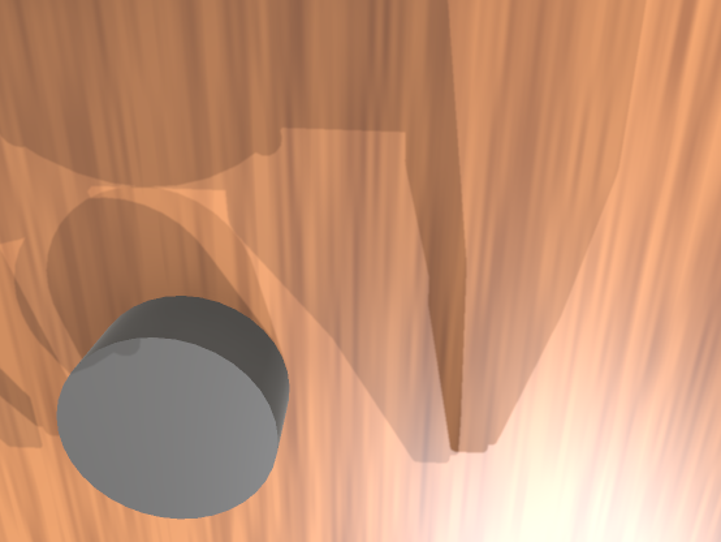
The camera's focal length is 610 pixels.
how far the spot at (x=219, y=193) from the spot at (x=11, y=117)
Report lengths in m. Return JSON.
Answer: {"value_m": 0.033}
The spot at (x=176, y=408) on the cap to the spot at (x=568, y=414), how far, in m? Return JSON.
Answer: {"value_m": 0.069}
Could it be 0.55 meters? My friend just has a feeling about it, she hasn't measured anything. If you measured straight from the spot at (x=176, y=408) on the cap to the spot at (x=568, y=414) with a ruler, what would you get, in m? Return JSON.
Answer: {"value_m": 0.069}
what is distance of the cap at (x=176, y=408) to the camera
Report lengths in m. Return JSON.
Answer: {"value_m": 0.096}
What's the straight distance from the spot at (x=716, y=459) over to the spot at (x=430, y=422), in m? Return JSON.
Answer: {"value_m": 0.054}
